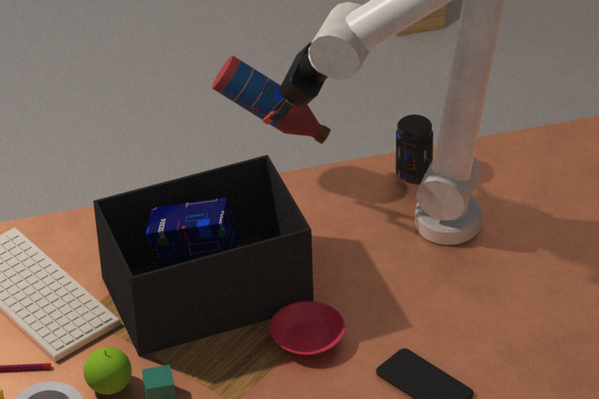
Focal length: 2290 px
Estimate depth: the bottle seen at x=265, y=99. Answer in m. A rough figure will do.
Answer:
3.8 m
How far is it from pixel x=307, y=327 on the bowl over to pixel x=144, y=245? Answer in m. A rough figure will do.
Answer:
0.3 m
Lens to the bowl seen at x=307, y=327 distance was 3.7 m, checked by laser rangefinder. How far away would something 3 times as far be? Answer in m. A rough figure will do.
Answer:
11.1 m
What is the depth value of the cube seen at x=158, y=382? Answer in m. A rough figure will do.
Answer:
3.6 m
